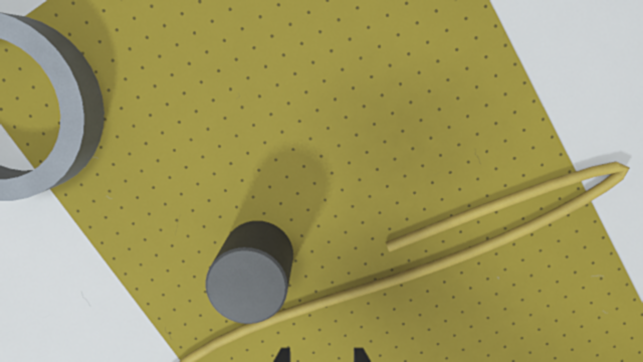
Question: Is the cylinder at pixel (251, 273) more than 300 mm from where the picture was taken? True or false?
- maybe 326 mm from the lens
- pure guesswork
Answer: false

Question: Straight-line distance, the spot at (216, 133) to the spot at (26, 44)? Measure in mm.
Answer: 105

